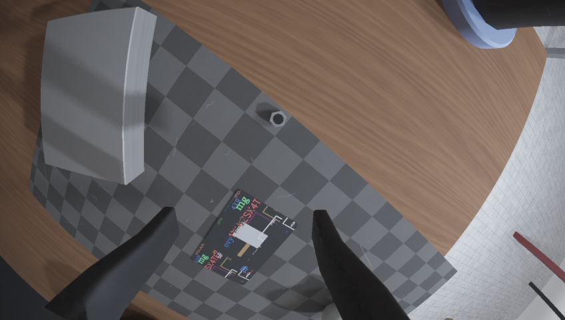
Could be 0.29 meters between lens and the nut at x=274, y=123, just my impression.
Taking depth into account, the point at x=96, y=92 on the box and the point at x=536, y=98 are 1.813 meters apart.
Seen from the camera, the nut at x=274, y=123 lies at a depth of 0.153 meters.
